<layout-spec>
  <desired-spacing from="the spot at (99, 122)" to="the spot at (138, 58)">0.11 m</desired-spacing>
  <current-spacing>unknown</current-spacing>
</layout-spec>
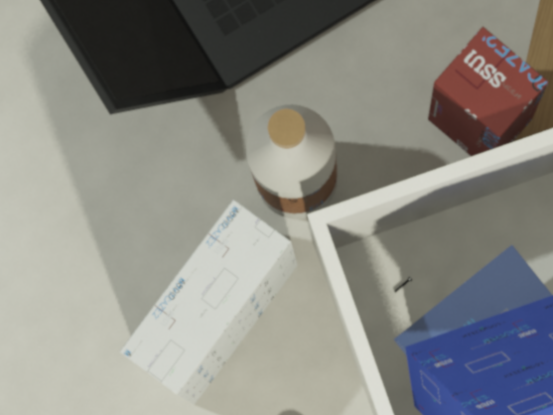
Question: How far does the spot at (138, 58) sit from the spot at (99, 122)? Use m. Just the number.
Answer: 0.14

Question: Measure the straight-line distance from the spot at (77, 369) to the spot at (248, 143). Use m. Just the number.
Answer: 0.31

